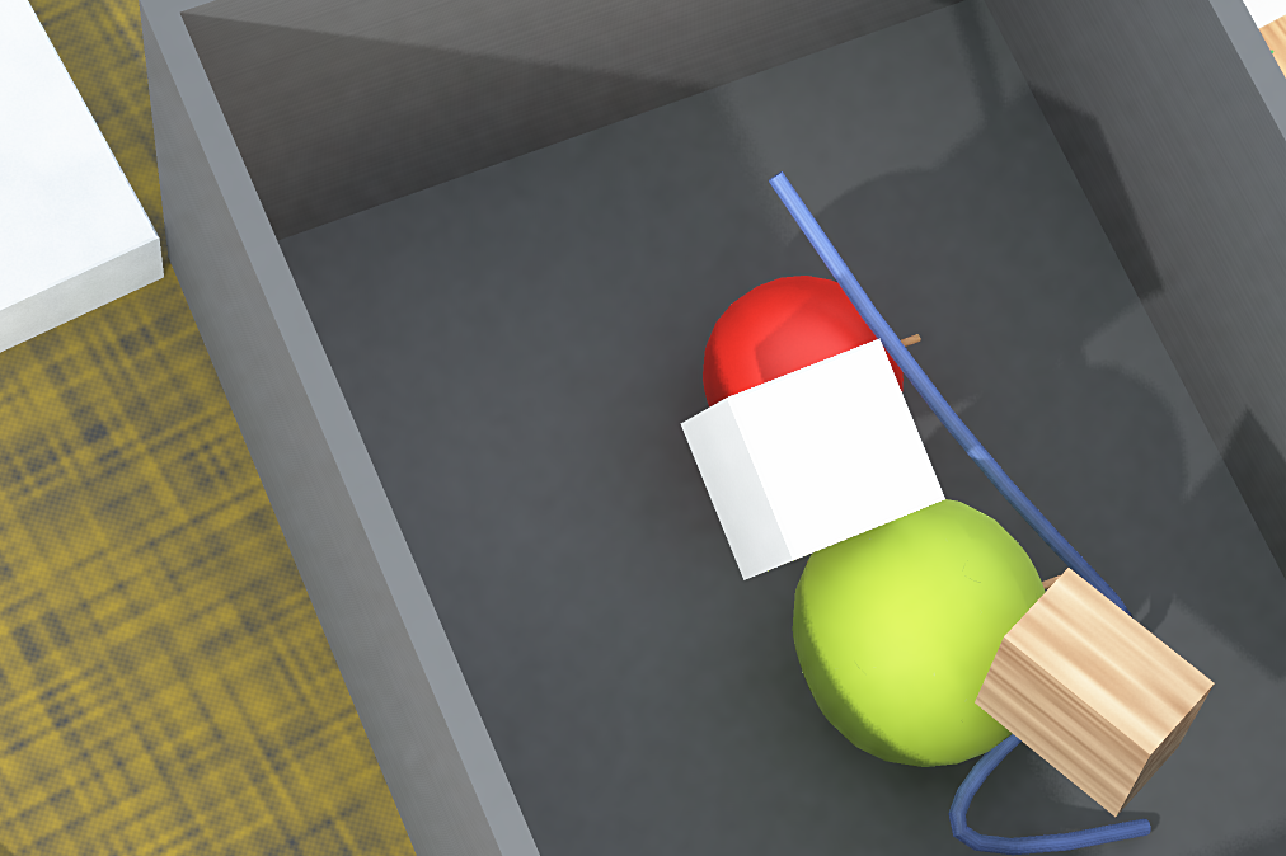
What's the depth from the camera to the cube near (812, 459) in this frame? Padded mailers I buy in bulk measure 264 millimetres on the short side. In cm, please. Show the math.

True span ≈ 6.6 cm
Opposite edges: (710, 498), (911, 418)
Span in pixels = √((911 - 710)² + (498 - 418)²) = 216 px
Focal length ≈ 4050 px
Distance = focal length · true span / span in pixels = 4050 · 6.6 / 216 = 123.8 cm
